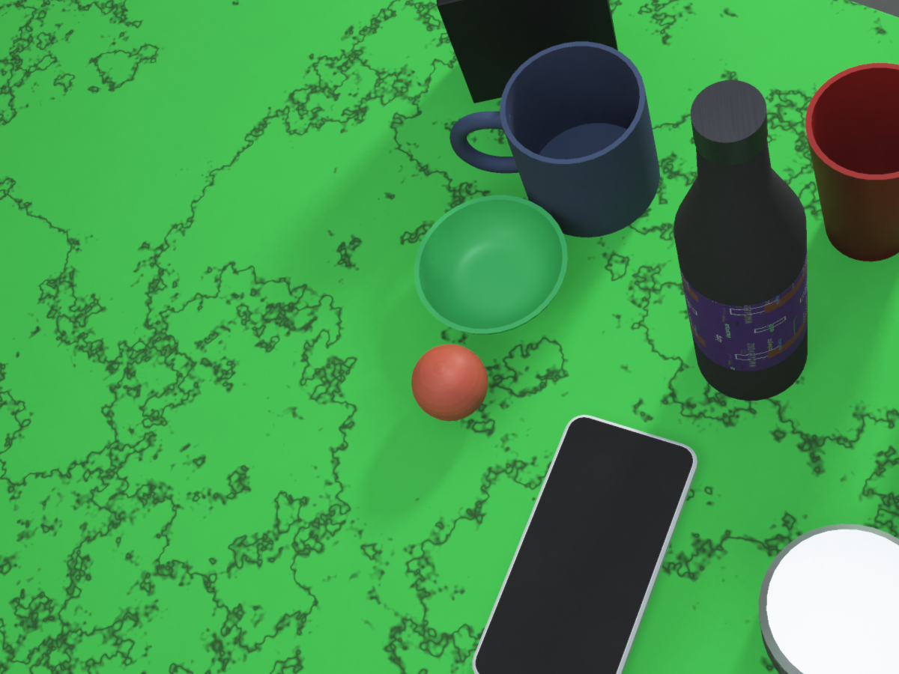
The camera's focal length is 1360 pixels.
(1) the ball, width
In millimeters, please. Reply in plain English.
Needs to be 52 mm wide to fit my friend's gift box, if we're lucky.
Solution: The width across the ball works out to 41 mm.
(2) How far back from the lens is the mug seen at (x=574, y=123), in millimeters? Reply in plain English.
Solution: Measured from the camera, the mug seen at (x=574, y=123) is 830 mm away.
